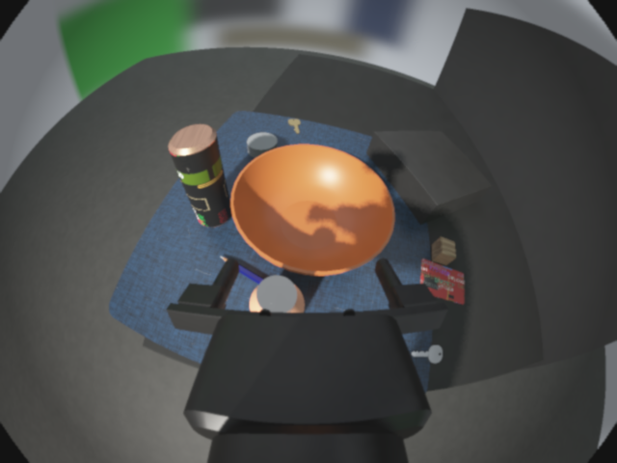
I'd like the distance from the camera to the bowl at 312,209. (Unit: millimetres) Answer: 324mm
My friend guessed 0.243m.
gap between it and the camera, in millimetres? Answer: 324mm
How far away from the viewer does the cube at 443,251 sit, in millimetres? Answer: 284mm
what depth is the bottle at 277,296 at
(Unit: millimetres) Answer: 158mm
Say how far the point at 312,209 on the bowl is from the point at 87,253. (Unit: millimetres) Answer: 1476mm
